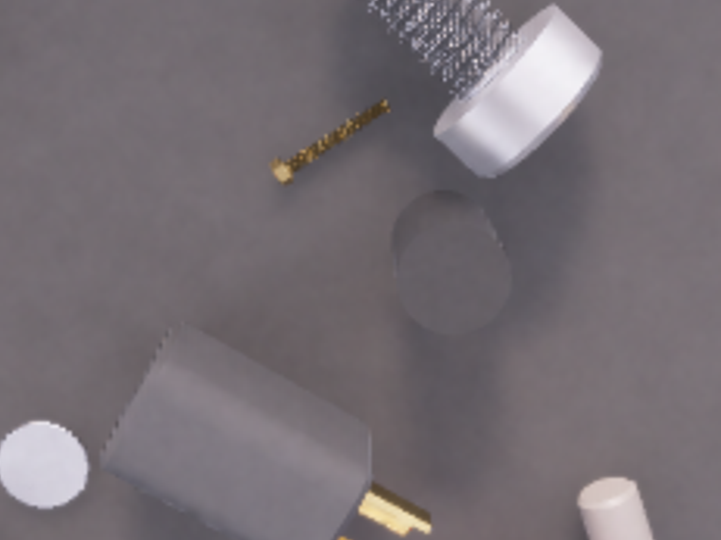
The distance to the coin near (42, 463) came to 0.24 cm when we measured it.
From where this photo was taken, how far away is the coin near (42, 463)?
Roughly 26.3 cm. The 0.24 cm figure must have the wrong number or unit.
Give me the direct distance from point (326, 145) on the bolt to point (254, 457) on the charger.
6 cm
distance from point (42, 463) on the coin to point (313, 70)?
9.5 cm
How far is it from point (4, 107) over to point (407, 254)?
8.3 cm
